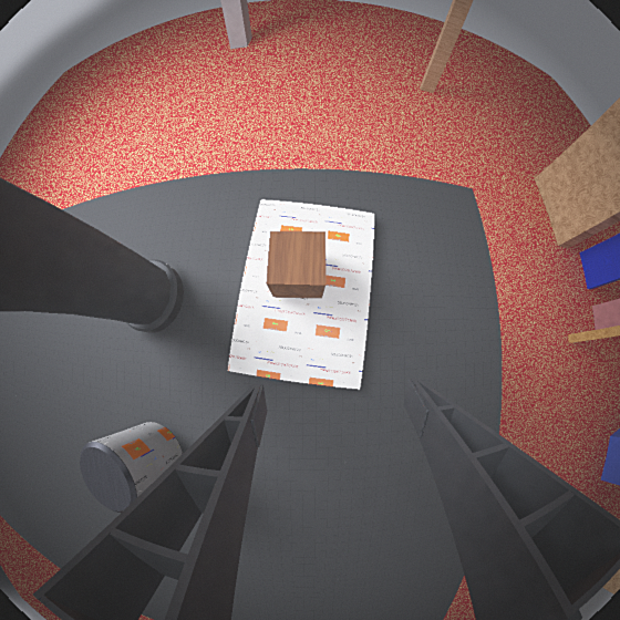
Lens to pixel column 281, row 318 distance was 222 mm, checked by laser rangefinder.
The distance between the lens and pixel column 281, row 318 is 222 mm.
